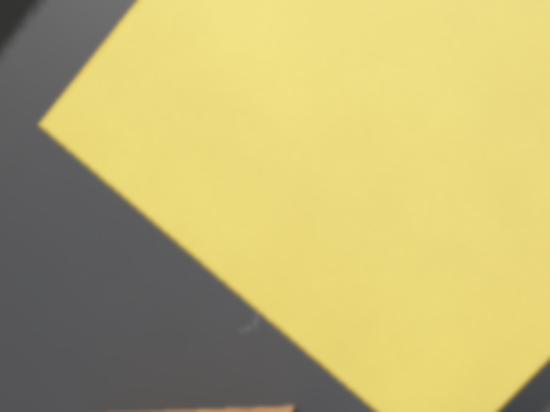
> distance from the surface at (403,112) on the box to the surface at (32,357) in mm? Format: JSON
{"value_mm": 94}
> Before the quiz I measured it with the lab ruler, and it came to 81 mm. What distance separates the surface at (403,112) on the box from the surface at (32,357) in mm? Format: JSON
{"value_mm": 81}
